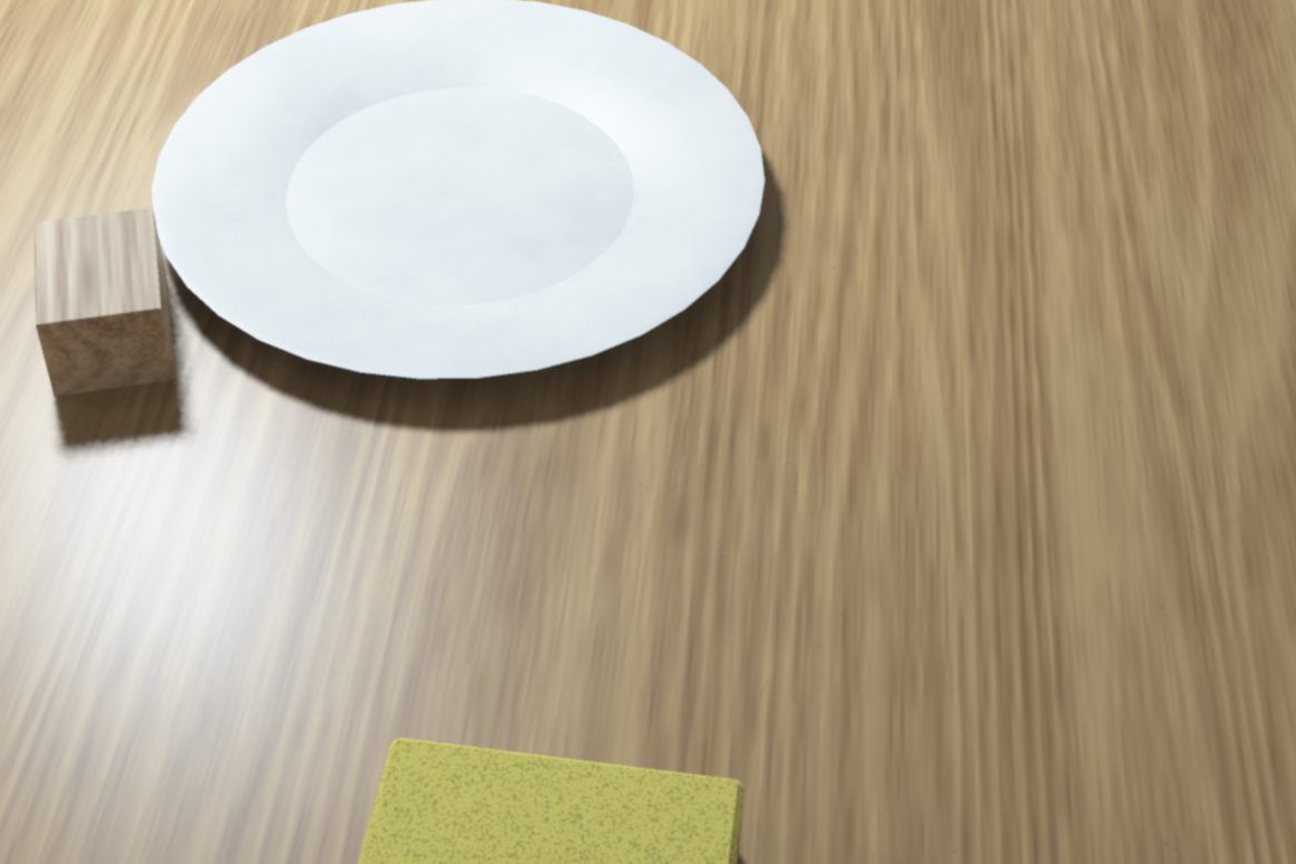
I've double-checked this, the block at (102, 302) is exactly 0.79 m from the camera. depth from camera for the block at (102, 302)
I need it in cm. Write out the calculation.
Depth = 79.0 cm (as stated)
So the depth is 79.0 cm.
